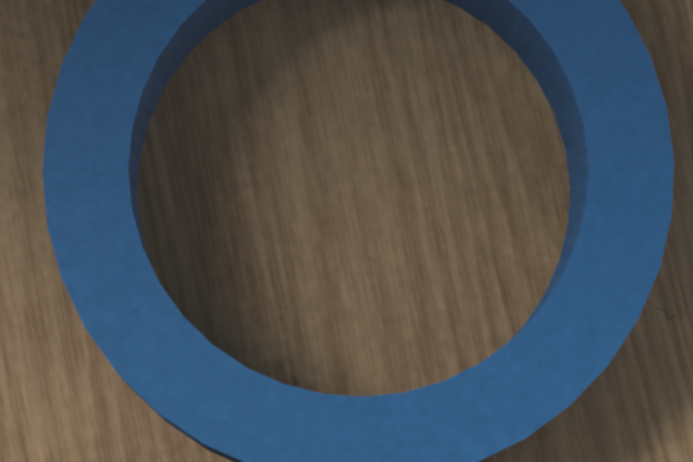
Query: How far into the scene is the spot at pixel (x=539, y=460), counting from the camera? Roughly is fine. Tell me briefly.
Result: I'd say 39 centimetres.
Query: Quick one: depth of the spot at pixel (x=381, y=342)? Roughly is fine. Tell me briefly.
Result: 39 centimetres.
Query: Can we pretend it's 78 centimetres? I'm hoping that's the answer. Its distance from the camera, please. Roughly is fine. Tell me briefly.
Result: 39 centimetres, roughly.
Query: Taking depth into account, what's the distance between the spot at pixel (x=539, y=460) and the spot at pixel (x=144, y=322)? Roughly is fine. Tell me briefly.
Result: approx 7 centimetres
